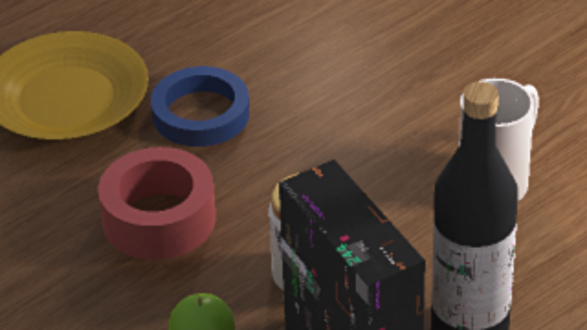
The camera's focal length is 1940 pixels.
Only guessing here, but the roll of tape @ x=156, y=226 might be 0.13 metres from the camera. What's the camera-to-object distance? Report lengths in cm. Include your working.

Actual size ≈ 11.3 cm
Opposite edges: (101, 211), (213, 195)
Size in pixels = √((213 − 101)² + (211 − 195)²) = 113 px
Distance = focal length × actual size / size in pixels = 1940 × 11.3 / 113 = 194.0 cm
